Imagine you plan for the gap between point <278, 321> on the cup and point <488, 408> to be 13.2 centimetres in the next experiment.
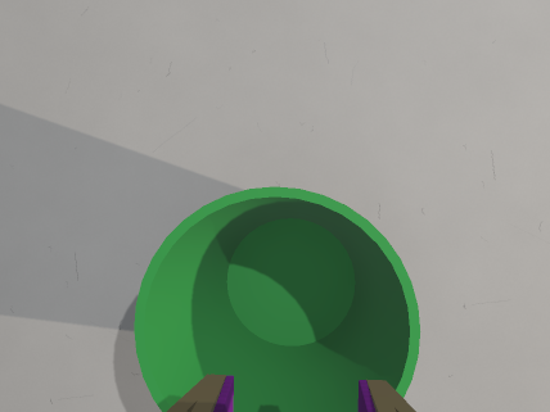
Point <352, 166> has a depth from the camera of 25.6 centimetres.
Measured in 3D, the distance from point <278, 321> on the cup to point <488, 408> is 9.5 centimetres.
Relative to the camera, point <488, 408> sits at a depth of 25.8 centimetres.
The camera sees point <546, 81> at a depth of 24.7 centimetres.
